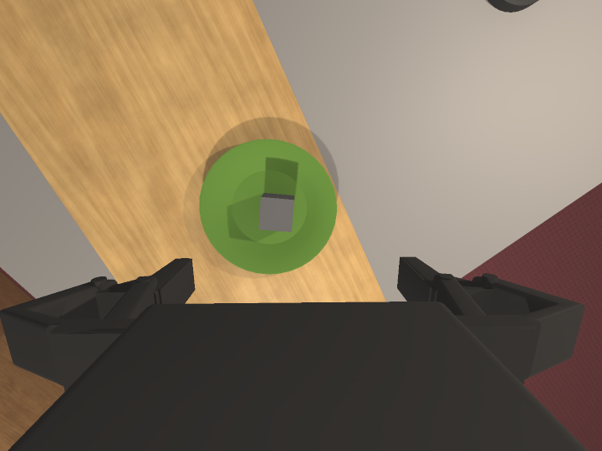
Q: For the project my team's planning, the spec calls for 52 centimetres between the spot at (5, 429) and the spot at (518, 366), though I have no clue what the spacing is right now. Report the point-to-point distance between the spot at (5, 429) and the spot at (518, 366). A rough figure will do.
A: 178 centimetres
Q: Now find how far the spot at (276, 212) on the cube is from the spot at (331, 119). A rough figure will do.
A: 15 centimetres
